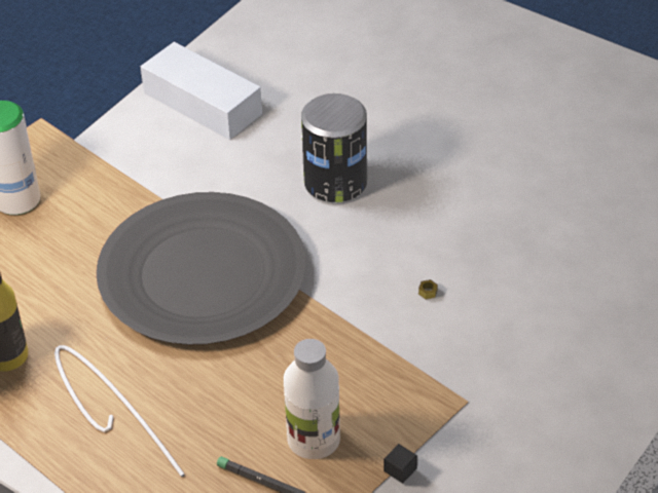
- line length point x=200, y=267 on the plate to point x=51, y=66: 1.38 meters.
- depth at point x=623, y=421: 1.58 meters.
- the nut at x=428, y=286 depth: 1.71 meters.
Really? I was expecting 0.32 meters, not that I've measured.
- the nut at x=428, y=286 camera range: 1.71 meters.
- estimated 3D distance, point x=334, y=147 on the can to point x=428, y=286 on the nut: 0.19 meters.
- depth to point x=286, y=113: 1.92 meters.
